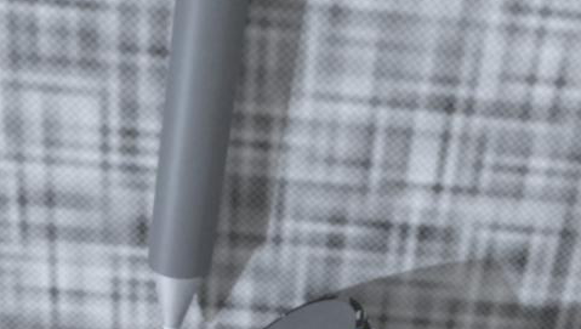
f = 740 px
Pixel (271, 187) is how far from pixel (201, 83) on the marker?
~30 mm
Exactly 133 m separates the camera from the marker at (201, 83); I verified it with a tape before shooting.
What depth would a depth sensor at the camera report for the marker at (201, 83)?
That 133 m doesn't fit this picture. I'd estimate 133 mm.
